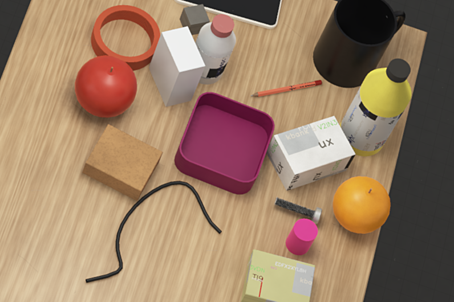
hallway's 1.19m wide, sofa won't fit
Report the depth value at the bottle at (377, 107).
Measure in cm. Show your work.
Real size ~ 6.5 cm
Edge pixels: (356, 93), (399, 118)
Apparent size = sqrt((399 - 356)**2 + (118 - 93)**2) = 50 px
Focal length ~ 1940 px
Distance = focal length * real size / apparent size = 1940 * 6.5 / 50 = 252.2 cm
